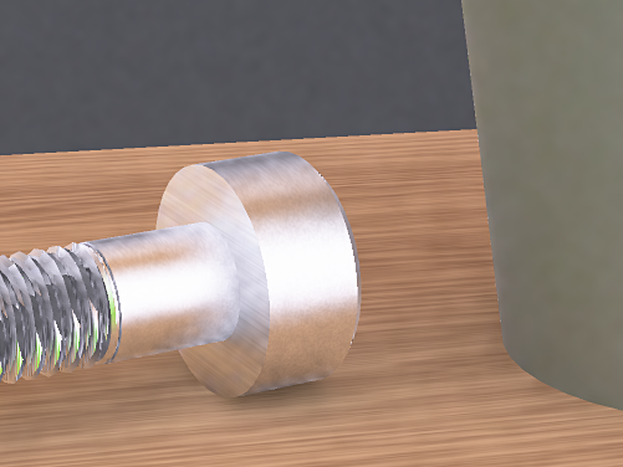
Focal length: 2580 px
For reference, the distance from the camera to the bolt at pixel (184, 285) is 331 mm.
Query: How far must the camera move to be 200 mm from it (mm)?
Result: It works out to 131 mm.
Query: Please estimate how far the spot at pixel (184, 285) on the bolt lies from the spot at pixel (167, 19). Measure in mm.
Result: It comes to 908 mm.
